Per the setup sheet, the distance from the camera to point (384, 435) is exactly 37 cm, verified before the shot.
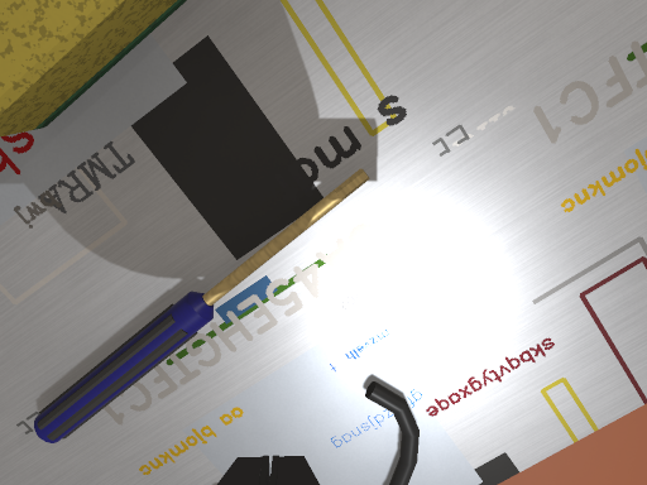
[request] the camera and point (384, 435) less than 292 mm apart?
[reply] No
